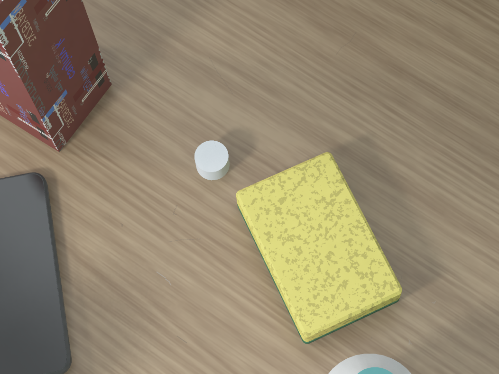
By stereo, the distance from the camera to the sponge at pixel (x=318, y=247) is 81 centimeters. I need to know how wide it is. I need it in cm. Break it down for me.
Depth = 81.0 cm, as given
Edges: (268, 270), (367, 222)
Apparent span = sqrt((367 - 268)^2 + (270 - 222)^2) = 110 px
Focal length ≈ 1110 px
Physical span = depth * apparent span / focal length = 81.0 * 110 / 1110 = 8.0 cm
